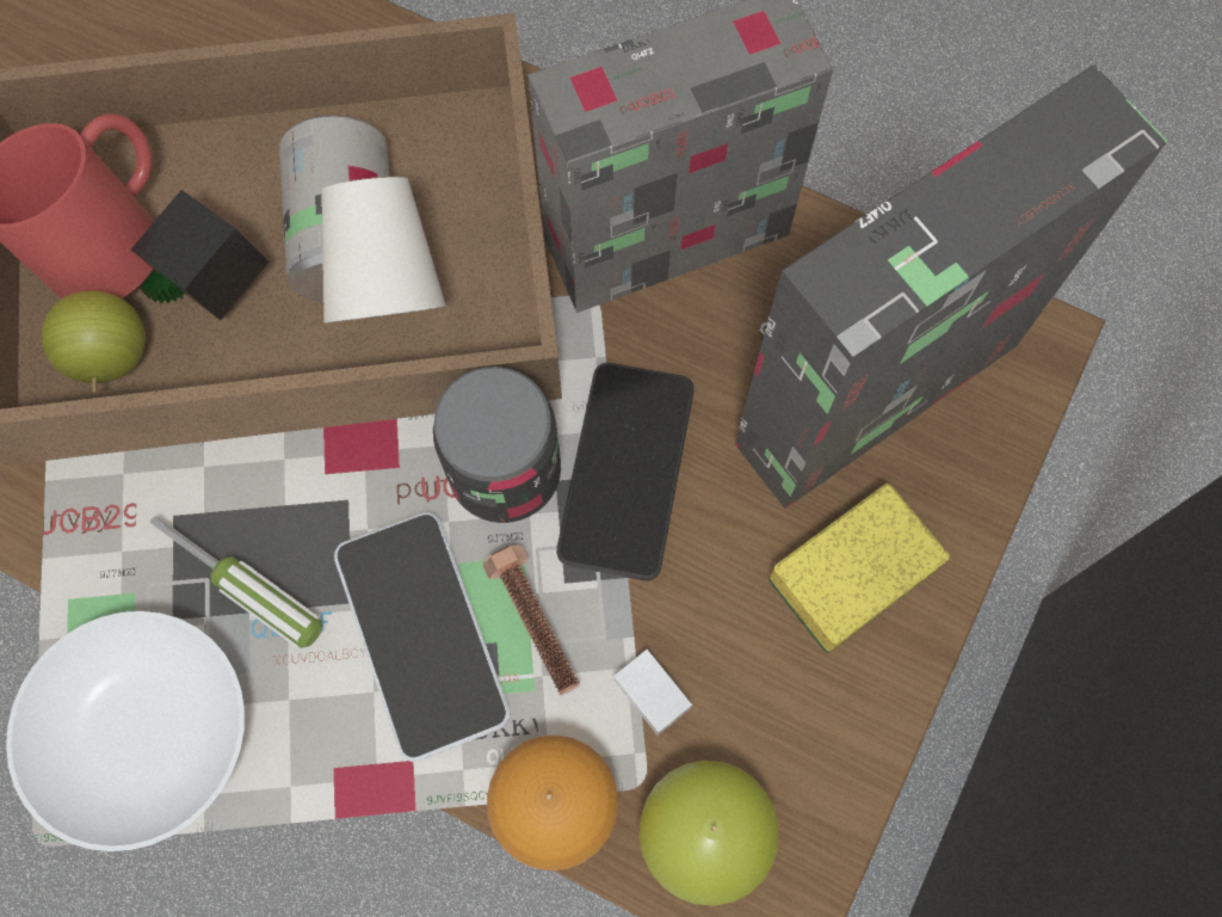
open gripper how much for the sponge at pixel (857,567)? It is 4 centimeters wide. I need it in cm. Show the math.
Actual span ≈ 4.0 cm (given)
So the width is 4.0 cm.
